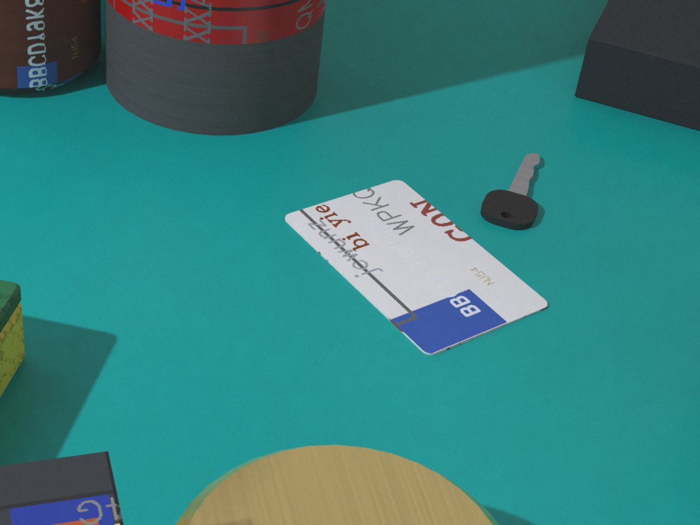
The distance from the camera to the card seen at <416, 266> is 17.4 inches.
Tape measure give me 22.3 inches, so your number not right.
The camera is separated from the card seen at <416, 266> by 22.3 inches.
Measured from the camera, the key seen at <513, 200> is 24.1 inches away.
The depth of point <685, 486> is 18.8 inches.
